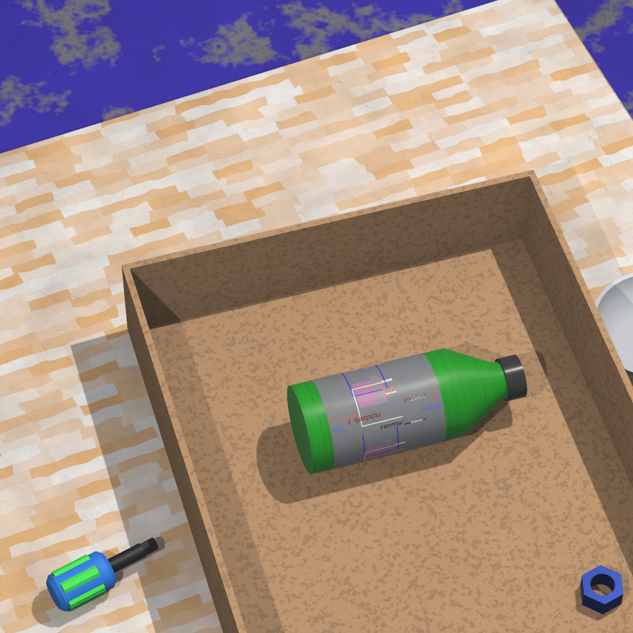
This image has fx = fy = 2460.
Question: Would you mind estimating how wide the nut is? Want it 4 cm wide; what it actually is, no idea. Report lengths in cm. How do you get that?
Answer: Depth ≈ 160.6 cm
Opposite edges: (581, 591), (622, 587)
Apparent span = √((622 − 581)² + (591 − 587)²) = 41 px
Actual span = depth × apparent span / focal length = 160.6 × 41 / 2460 = 2.7 cm
